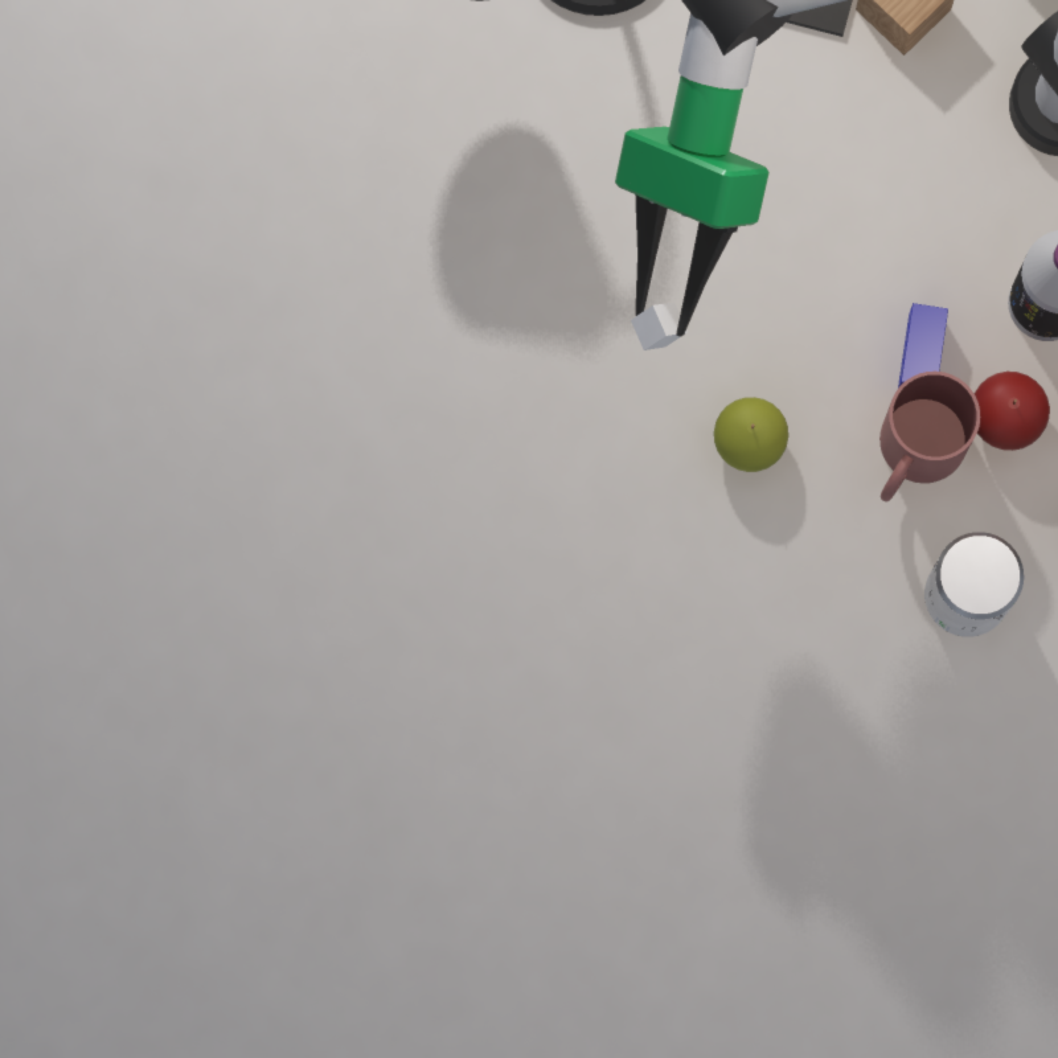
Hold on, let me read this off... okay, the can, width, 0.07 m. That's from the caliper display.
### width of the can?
0.07 m wide.

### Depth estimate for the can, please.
It's 2.78 m away.

